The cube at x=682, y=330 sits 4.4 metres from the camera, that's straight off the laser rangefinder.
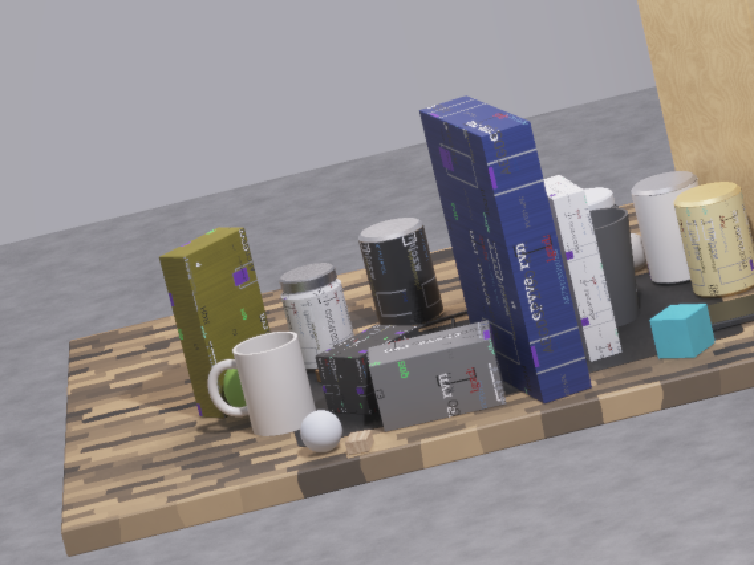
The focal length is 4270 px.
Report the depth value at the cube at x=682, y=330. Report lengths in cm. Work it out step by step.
Distance from the camera = 440.0 cm, as given
No estimate is needed, so the answer is 440.0 cm.
